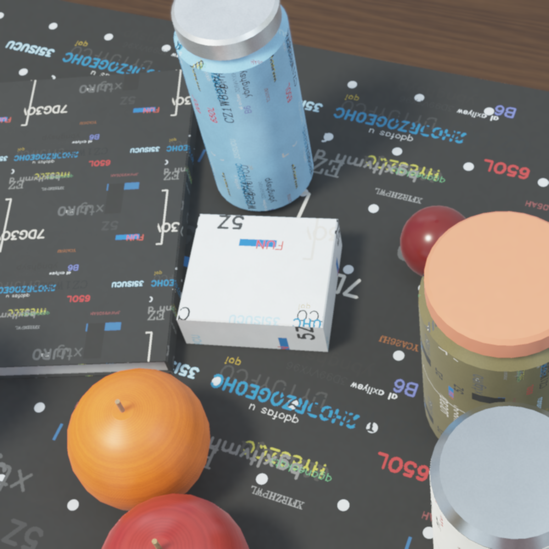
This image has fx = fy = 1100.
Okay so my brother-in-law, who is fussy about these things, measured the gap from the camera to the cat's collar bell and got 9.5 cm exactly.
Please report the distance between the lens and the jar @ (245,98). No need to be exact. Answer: 60 cm.
